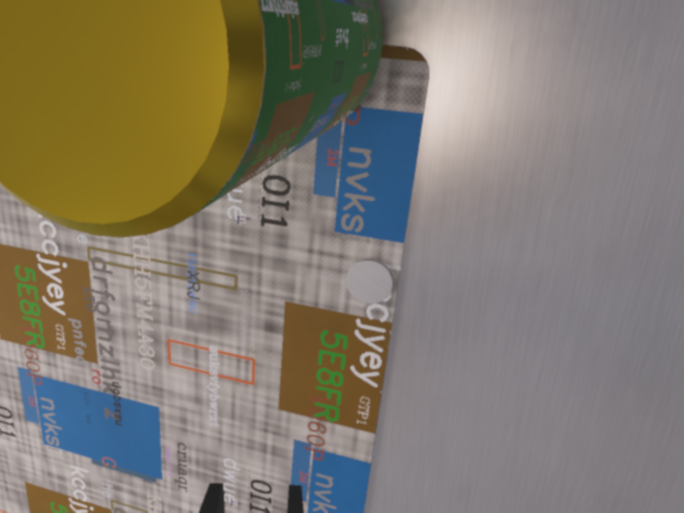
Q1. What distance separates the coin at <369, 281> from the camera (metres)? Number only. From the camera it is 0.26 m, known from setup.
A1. 0.26

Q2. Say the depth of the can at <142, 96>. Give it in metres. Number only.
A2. 0.1

